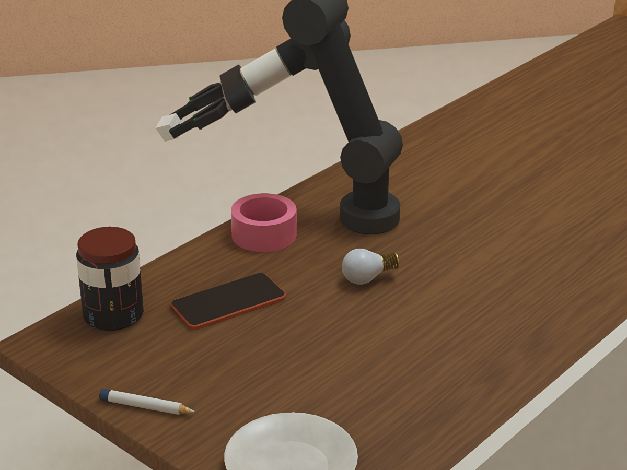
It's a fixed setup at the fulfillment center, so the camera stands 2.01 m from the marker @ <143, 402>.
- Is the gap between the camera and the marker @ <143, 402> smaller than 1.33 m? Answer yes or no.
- No.
